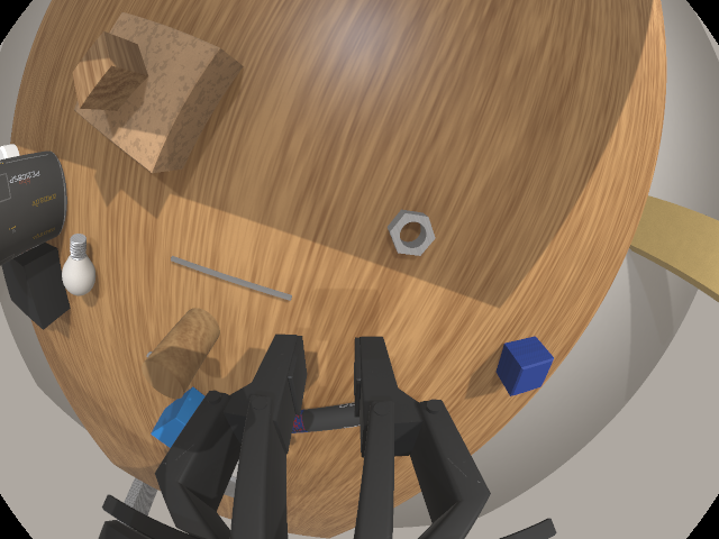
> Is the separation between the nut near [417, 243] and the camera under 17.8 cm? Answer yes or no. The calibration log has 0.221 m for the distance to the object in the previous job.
yes
